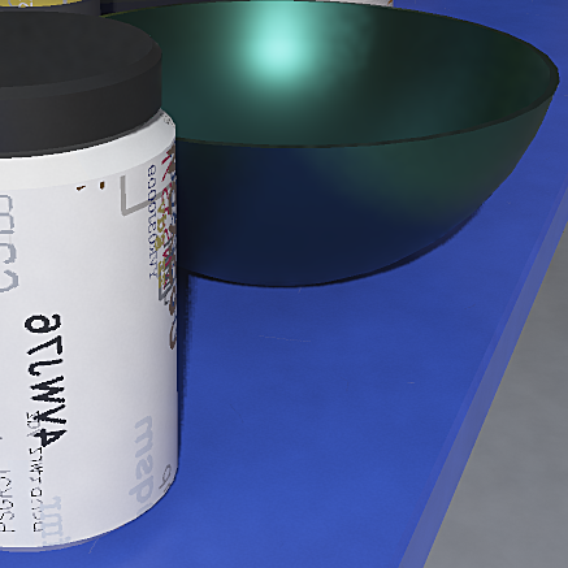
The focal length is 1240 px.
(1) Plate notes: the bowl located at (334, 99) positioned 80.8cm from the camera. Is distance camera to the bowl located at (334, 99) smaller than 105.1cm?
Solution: yes
